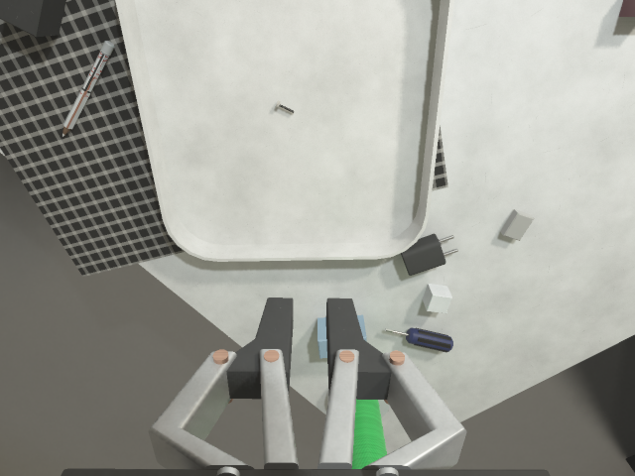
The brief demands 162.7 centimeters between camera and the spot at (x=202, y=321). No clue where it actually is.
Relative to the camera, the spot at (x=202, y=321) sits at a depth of 133 centimeters.
